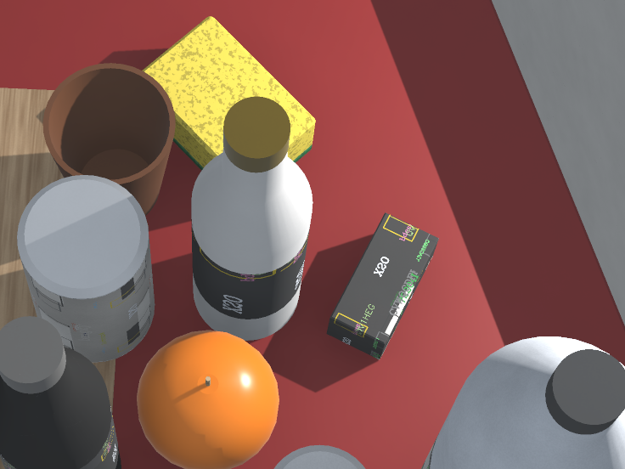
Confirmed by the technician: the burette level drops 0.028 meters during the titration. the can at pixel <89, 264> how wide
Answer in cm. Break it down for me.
Depth ≈ 93.1 cm
Opposite edges: (28, 283), (149, 253)
Size in pixels = sqrt((149 - 28)^2 + (283 - 253)^2) = 125 px
Focal length ≈ 1860 px
Actual size = depth * size in pixels / focal length = 93.1 * 125 / 1860 = 6.3 cm
